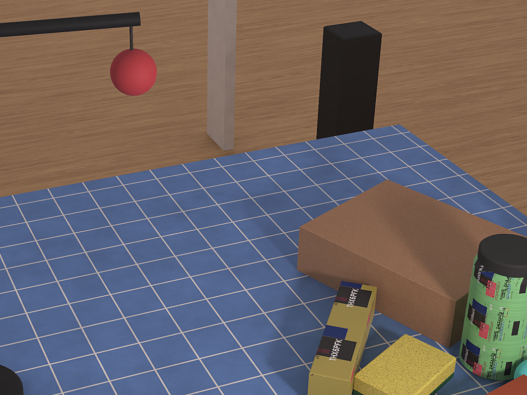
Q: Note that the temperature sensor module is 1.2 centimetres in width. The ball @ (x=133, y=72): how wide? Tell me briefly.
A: Around 4.2 centimetres across.
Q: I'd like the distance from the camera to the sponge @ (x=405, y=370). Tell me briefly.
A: It's roughly 109.4 centimetres from the lens.
